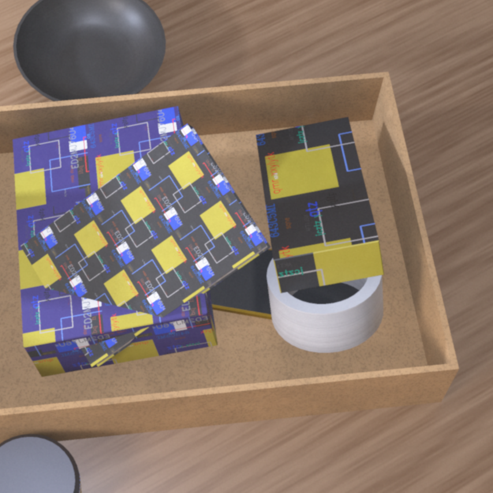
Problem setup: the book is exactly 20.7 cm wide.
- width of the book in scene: 20.7 cm
